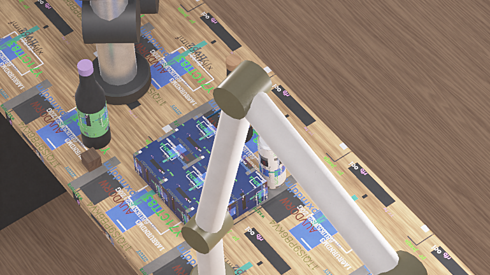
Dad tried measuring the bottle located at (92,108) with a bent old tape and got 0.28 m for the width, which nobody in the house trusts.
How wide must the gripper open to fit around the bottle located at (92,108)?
Maybe 0.06 m.
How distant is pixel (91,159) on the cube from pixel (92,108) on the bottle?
Straight line: 0.11 m.
